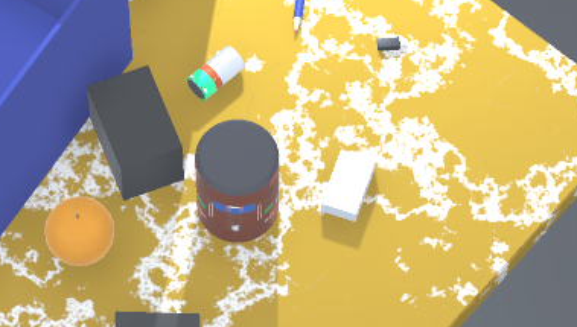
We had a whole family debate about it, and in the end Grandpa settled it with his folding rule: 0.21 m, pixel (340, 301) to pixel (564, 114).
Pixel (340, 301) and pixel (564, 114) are 0.21 m apart.
